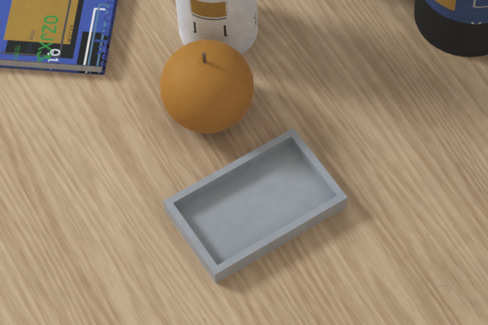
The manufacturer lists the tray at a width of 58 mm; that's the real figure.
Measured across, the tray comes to 58 mm.
